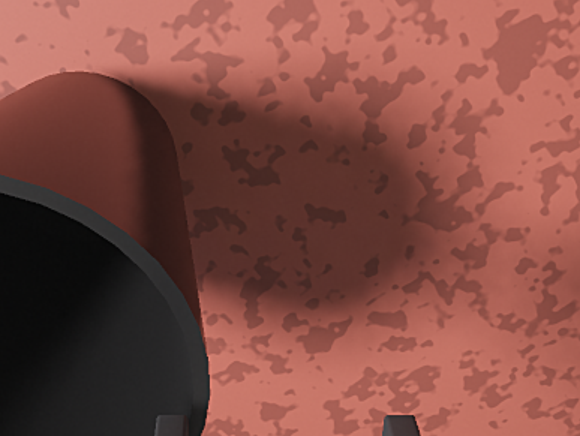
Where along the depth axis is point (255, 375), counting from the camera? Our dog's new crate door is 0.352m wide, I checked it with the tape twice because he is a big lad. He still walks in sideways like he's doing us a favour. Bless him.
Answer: Estimated at 0.264m.
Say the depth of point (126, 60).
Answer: About 0.21m from the camera.
